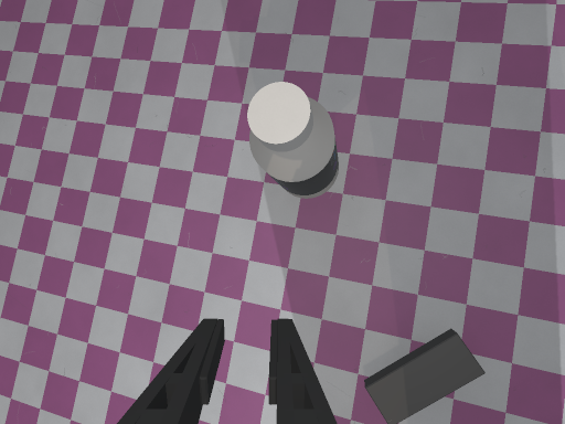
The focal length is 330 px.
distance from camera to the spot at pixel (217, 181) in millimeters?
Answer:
271 millimetres.
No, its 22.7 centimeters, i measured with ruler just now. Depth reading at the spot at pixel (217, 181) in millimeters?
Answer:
227 millimetres.
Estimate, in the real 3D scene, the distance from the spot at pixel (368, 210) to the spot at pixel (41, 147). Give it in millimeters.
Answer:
252 millimetres.
